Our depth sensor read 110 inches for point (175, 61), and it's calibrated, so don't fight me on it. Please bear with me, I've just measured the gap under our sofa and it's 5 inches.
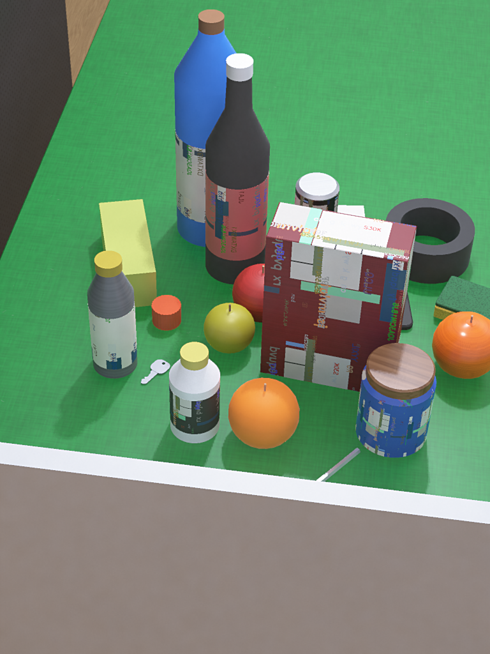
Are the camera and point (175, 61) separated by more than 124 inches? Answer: no
